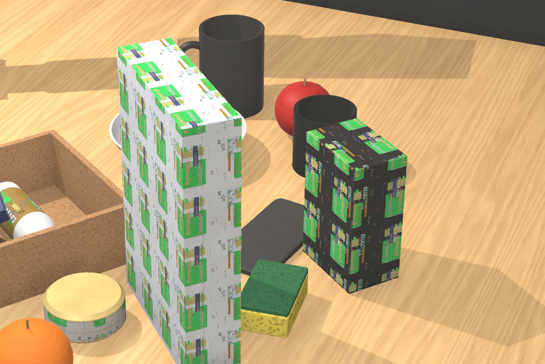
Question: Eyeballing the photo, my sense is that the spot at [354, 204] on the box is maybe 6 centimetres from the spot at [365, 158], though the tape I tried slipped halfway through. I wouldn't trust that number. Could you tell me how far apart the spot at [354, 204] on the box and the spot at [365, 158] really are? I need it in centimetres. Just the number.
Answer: 5

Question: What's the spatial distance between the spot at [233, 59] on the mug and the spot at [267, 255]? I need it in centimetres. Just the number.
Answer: 35

